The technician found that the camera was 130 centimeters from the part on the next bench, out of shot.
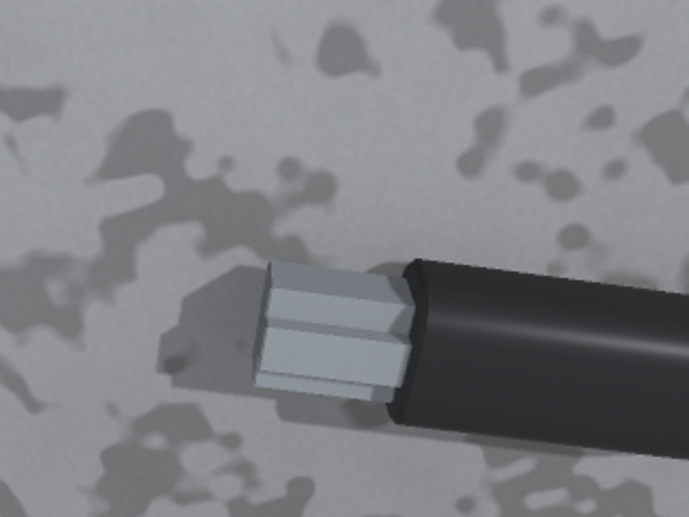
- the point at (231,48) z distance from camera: 11 centimeters
